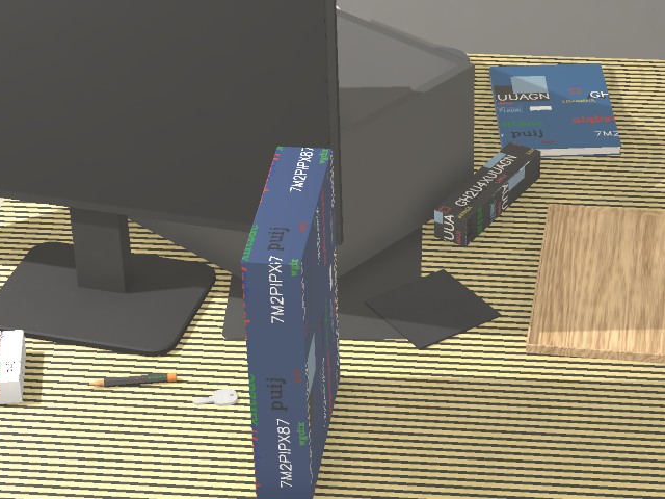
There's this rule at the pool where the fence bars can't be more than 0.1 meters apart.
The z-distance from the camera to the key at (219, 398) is 2.1 meters.
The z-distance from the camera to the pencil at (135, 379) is 2.1 meters.
